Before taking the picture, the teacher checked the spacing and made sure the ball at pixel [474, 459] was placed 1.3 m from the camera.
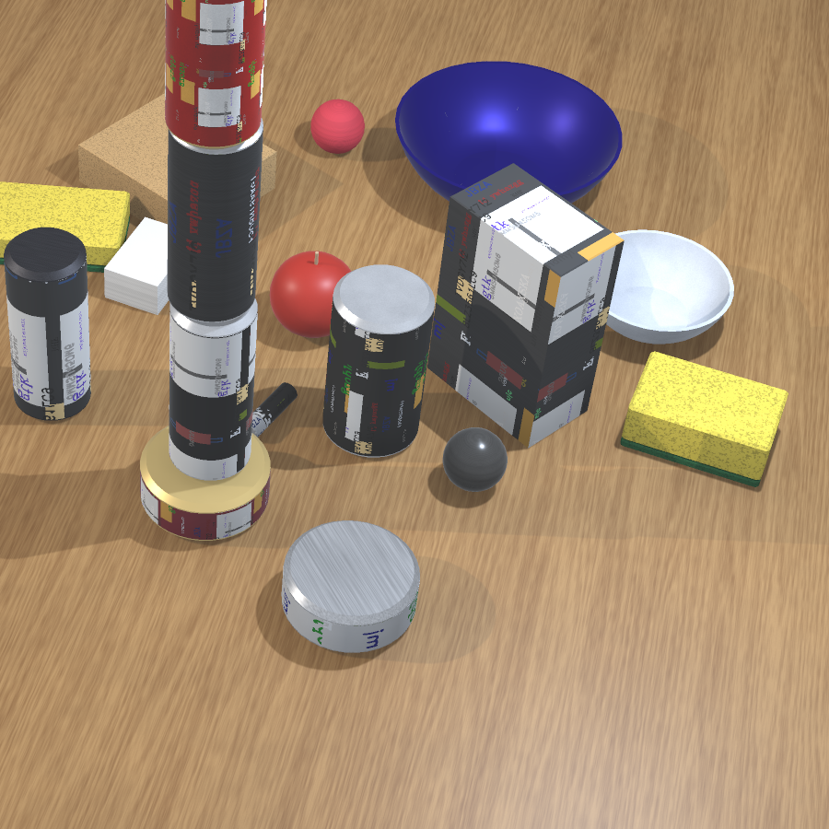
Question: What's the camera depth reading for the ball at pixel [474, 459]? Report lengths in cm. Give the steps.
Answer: Depth = 130.0 cm (your figure)
No estimate is needed, so the answer is 130.0 cm.
